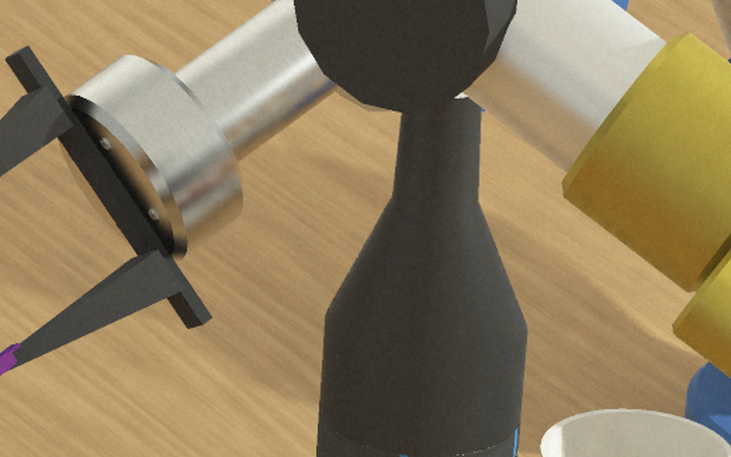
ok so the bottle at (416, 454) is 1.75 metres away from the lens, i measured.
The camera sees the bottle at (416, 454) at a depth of 1.75 metres.
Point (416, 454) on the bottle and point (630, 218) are 0.32 metres apart.
